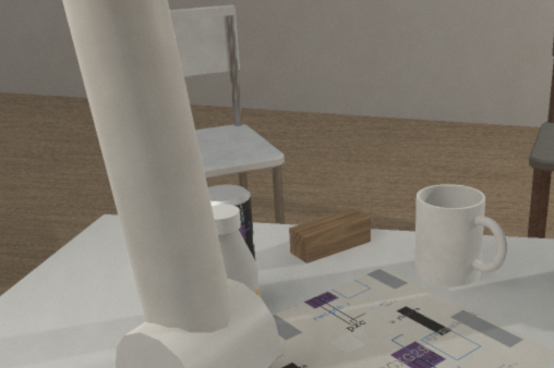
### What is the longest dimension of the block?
Maybe 10 cm.

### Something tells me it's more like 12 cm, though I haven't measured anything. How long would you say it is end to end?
It's about 10 cm long.

